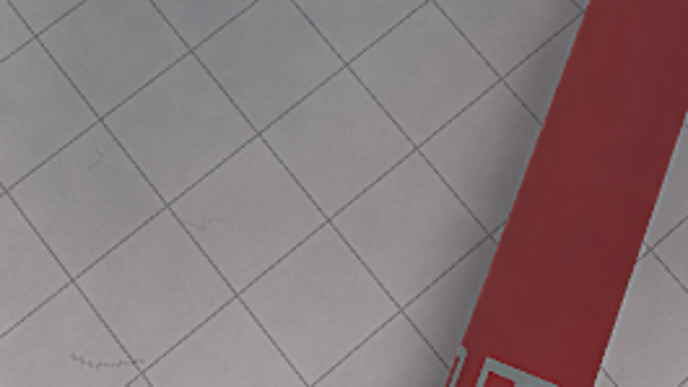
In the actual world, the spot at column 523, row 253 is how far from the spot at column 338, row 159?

1.4 inches.

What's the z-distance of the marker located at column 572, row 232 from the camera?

4.7 inches.

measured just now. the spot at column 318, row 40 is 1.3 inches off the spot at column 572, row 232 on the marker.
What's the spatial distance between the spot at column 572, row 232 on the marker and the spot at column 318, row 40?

1.3 inches.

